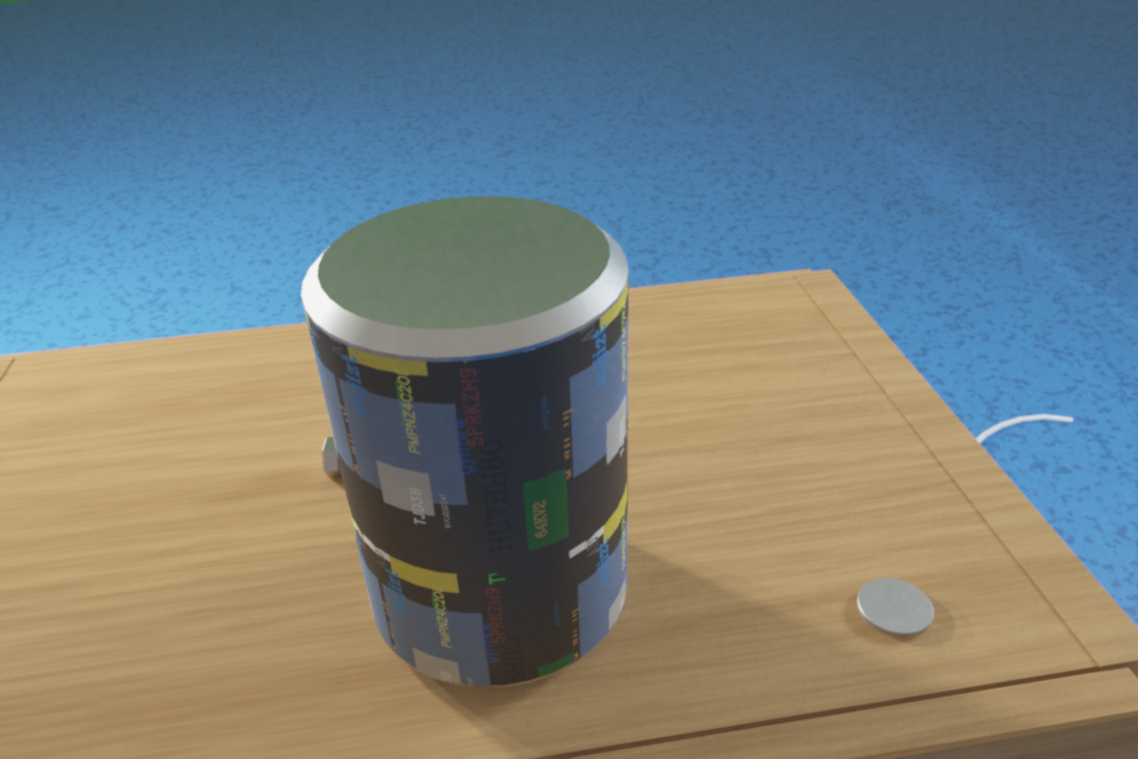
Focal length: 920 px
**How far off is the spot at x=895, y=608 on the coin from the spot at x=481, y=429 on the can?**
5 inches or so.

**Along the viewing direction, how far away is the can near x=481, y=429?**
Around 8 inches.

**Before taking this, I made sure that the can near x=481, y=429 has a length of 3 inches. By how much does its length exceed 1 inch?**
That comes to 2 inches.

